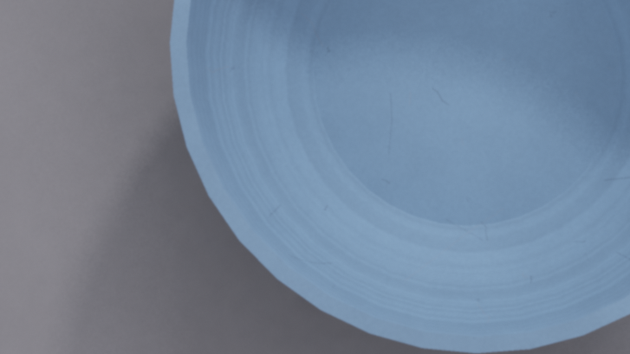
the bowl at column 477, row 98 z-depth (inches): 18
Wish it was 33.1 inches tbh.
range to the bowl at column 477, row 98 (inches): 18
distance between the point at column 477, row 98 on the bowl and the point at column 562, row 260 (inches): 1.5
